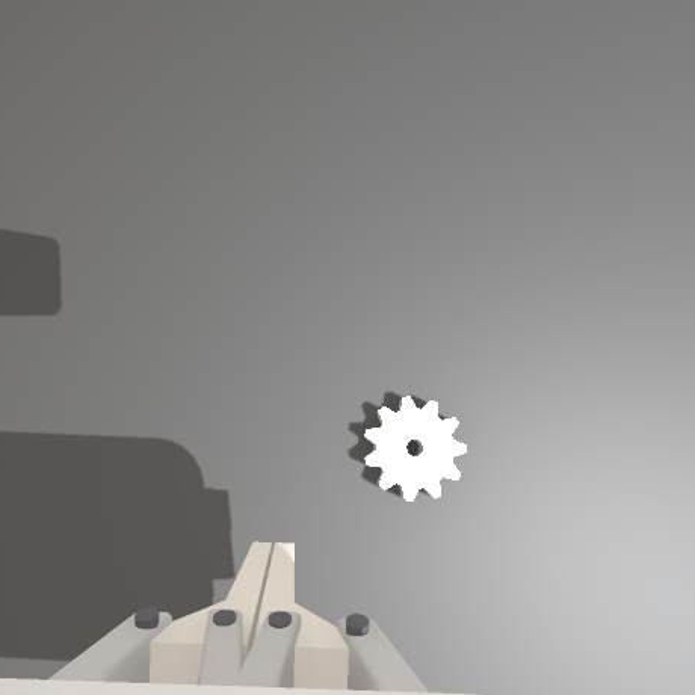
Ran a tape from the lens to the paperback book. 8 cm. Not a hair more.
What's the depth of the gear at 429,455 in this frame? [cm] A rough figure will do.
17 cm
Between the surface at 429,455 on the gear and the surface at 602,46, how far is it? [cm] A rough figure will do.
19 cm
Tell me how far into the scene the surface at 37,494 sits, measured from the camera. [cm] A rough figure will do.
18 cm
